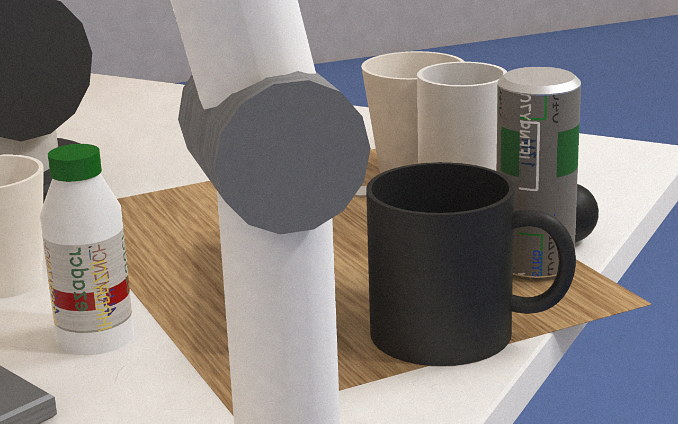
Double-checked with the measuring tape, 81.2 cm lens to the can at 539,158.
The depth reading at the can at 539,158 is 81.2 cm.
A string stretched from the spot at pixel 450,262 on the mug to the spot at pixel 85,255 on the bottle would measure 21.4 cm.
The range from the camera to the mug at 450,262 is 72 cm.
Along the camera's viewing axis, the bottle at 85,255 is 74.9 cm out.
